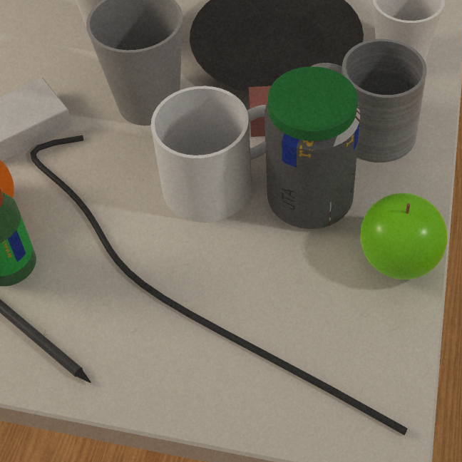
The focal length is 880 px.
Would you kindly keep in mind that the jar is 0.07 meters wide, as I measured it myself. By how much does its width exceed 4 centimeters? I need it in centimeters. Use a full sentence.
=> Going by the figure you gave, it's 3 centimeters.
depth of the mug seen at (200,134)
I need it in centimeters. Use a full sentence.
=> Along the camera's viewing axis, the mug seen at (200,134) is 76.1 centimeters out.
